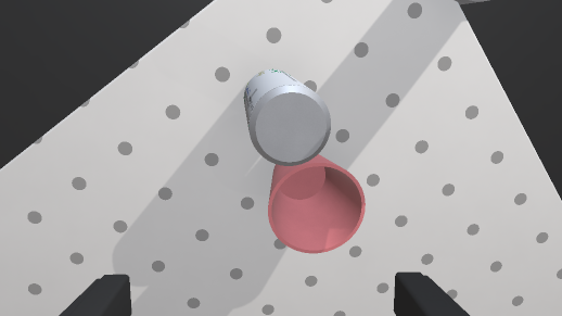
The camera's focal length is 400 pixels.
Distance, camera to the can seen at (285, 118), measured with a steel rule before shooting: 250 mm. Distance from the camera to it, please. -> 250 mm
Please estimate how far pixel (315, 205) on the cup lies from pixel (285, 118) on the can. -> approximately 164 mm
